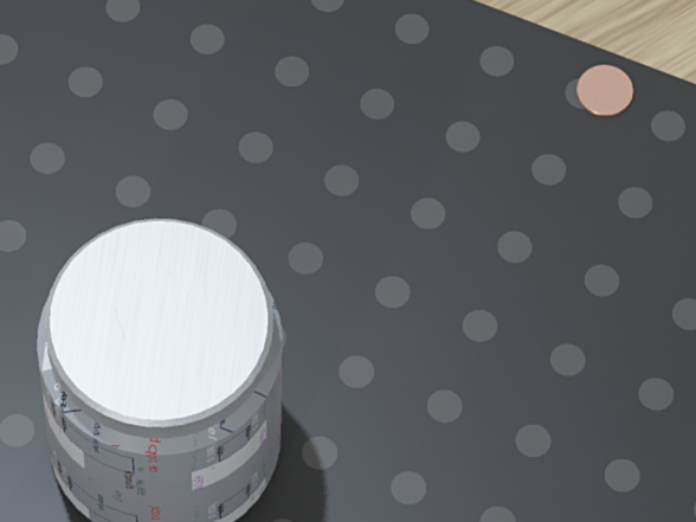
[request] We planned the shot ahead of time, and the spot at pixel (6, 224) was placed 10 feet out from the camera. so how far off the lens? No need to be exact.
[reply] 10 feet.
